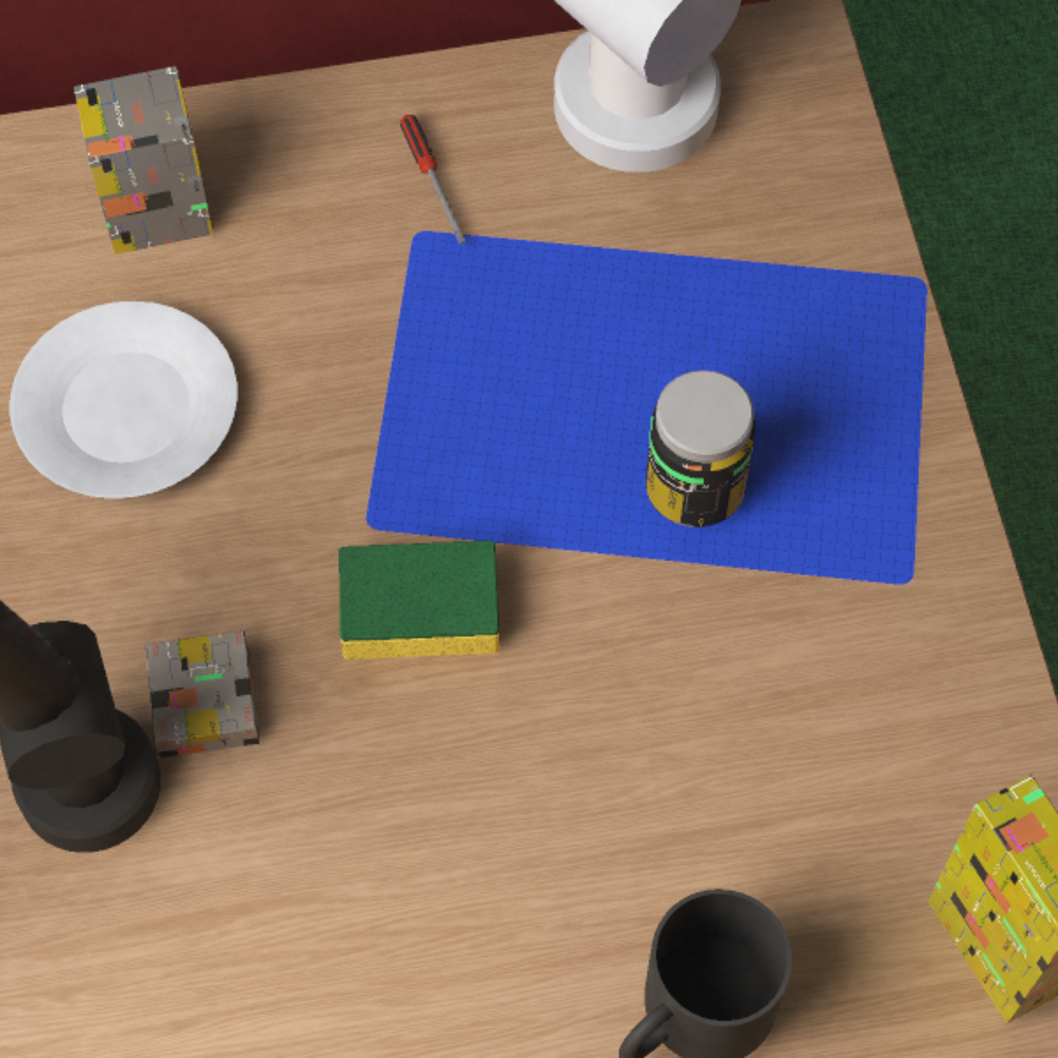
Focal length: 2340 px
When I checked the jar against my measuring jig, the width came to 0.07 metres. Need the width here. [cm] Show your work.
Physical size ≈ 7.0 cm (from the question)
So the width is 7.0 cm.
